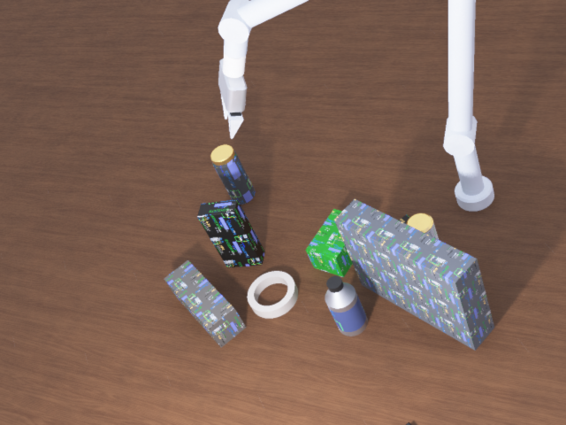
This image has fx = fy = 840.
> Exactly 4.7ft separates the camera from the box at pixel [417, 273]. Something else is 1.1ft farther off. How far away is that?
5.8ft.
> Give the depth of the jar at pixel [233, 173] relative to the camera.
6.1ft.
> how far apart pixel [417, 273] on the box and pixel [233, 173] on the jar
1.9ft.
